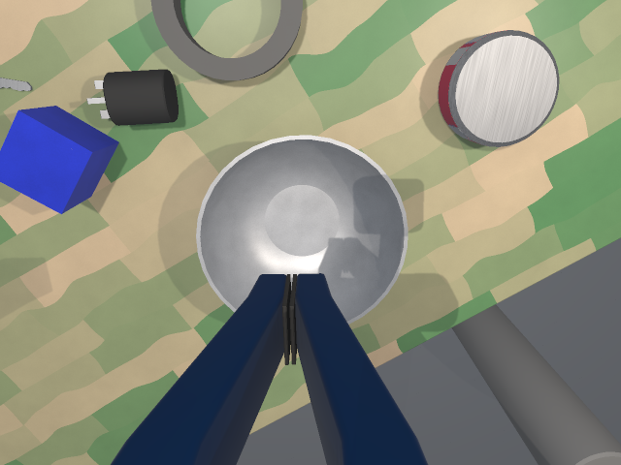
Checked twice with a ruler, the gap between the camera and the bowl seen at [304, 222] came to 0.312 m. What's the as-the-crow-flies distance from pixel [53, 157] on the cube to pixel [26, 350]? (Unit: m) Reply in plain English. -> Straight line: 0.164 m.
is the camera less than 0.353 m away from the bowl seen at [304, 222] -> yep
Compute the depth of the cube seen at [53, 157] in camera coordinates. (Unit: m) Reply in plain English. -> 0.255 m from the camera.
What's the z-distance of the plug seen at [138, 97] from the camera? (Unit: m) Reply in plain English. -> The depth is 0.258 m.
